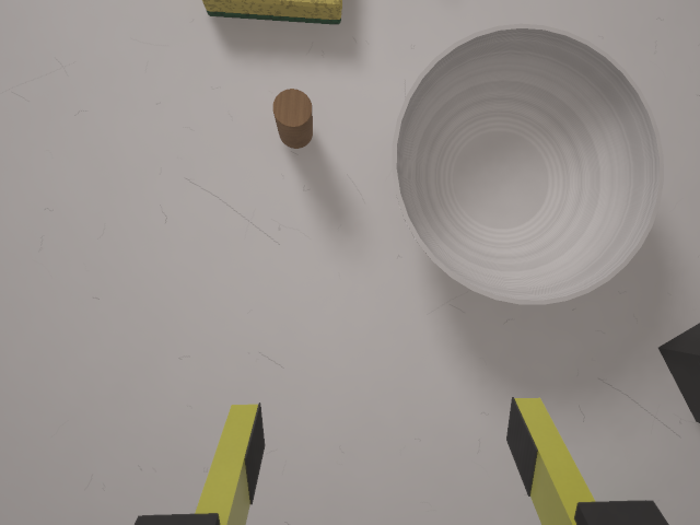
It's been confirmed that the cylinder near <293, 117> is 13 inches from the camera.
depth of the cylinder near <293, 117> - 13 inches
